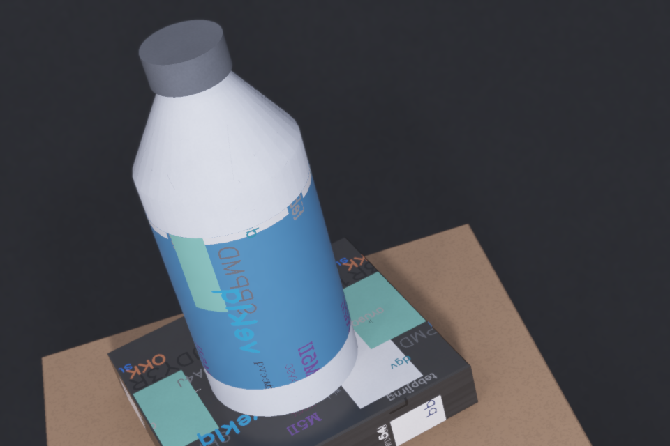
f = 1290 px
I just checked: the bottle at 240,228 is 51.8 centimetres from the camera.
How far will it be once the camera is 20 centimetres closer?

31.8 centimetres

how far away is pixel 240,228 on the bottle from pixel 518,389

16.3 centimetres

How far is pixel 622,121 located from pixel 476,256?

44.6 centimetres

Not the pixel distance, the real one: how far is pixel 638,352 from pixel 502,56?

42 centimetres

